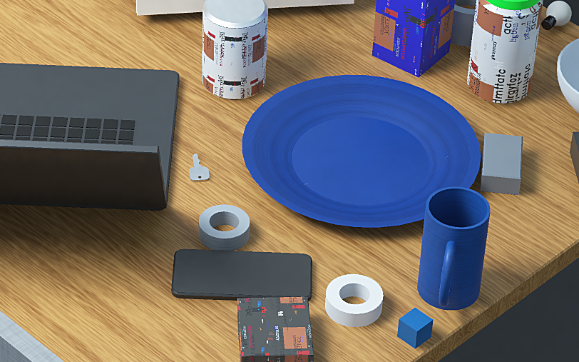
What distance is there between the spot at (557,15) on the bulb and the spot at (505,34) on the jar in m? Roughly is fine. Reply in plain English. The Euclidean distance from the spot at (557,15) on the bulb to the spot at (505,34) on the jar measures 0.2 m.
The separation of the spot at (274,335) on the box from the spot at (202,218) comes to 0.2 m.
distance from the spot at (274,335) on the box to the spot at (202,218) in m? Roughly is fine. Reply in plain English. From the spot at (274,335) on the box to the spot at (202,218) it is 0.2 m.
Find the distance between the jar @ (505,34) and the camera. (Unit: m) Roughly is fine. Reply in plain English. Measured from the camera, the jar @ (505,34) is 2.3 m away.
